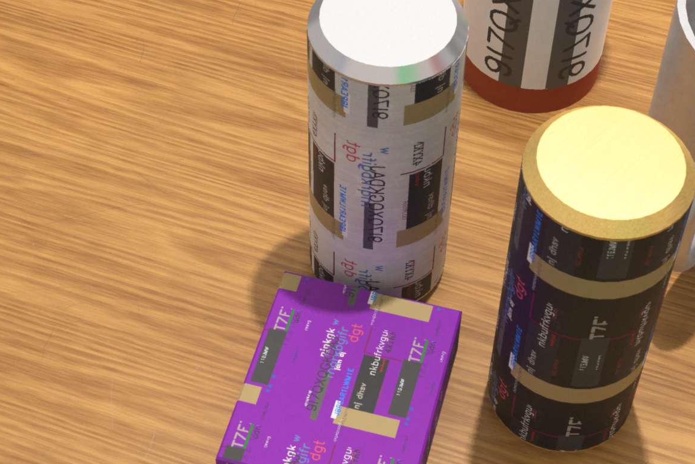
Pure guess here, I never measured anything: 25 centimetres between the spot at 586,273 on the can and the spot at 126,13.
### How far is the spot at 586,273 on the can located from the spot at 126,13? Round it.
Roughly 30 centimetres

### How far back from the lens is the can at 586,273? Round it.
Roughly 47 centimetres

